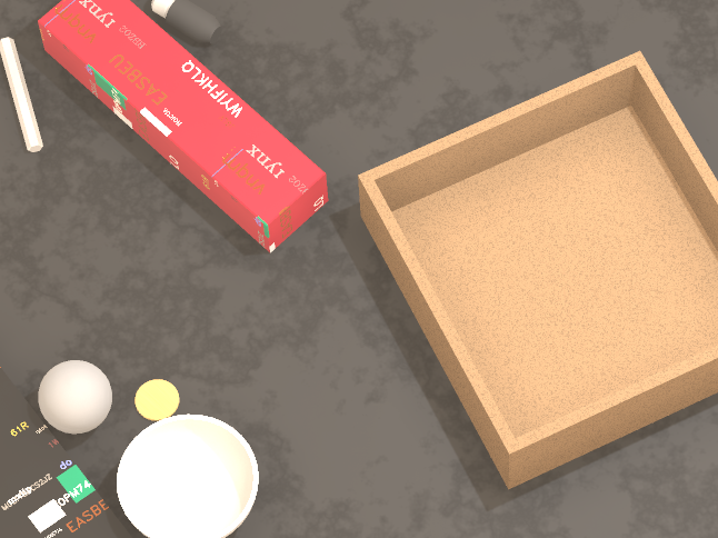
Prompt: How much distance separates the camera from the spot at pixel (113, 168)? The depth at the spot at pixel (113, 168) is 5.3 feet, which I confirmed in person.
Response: 5.3 feet.

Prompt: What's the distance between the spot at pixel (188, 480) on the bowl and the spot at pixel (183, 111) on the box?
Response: 0.6 feet.

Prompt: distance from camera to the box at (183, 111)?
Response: 5.2 feet.

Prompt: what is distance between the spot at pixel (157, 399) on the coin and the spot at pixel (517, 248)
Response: 0.6 feet.

